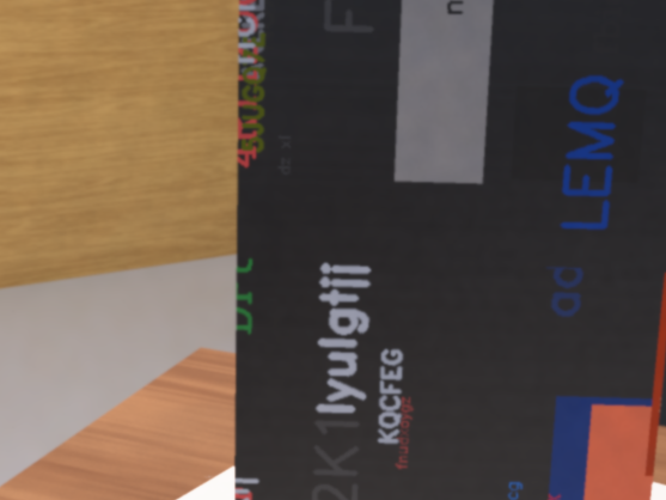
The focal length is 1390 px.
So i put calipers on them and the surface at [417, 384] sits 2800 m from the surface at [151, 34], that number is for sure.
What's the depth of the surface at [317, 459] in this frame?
229mm.
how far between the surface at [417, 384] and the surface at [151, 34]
I think there's been a mix-up: it looks like 2813mm, not 2800 m.
